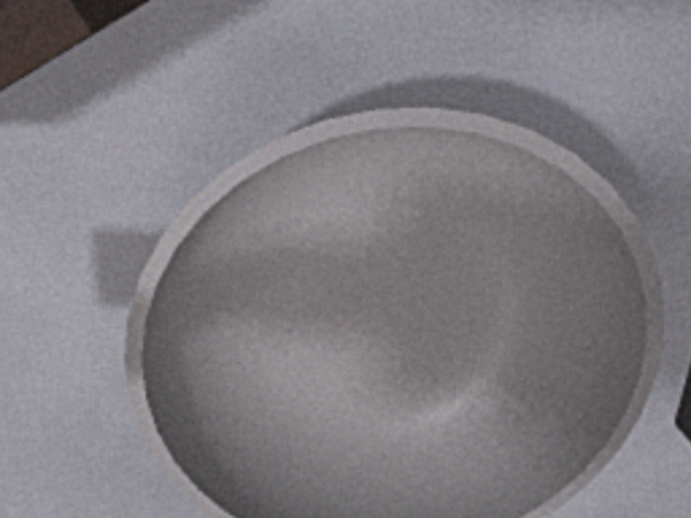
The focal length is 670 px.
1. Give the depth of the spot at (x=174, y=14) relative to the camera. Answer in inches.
4.5
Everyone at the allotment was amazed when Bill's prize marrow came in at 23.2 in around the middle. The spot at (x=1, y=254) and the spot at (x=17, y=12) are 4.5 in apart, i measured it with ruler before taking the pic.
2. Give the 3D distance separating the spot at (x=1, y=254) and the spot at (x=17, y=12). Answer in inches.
4.5
